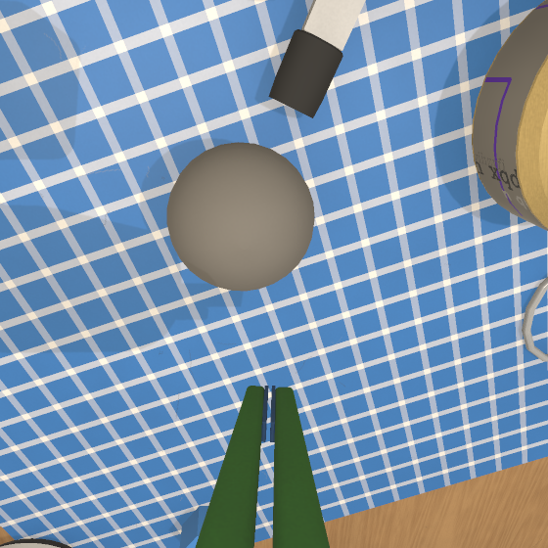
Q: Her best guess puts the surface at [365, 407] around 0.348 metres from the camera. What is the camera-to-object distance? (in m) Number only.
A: 0.209
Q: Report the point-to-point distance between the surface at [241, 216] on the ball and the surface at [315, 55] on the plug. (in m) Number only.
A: 0.056
